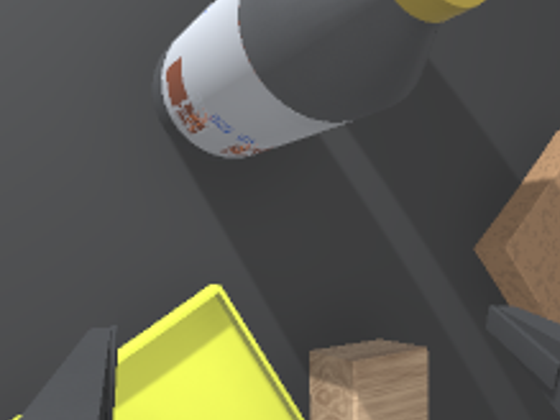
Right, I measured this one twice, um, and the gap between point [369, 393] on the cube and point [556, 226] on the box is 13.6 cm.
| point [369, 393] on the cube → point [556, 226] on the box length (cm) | 13.6 |
